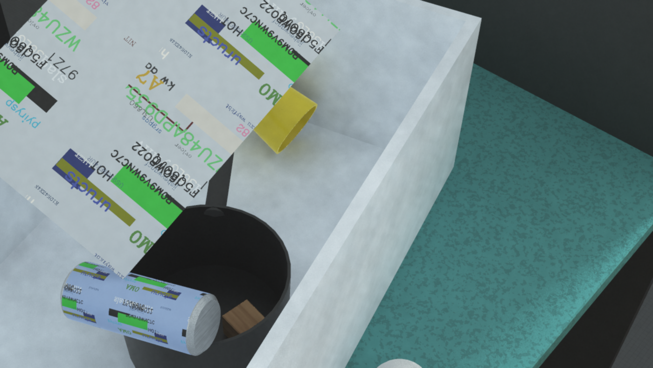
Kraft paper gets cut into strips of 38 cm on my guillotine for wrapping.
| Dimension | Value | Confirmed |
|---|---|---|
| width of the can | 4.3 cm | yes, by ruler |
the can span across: 4.3 cm
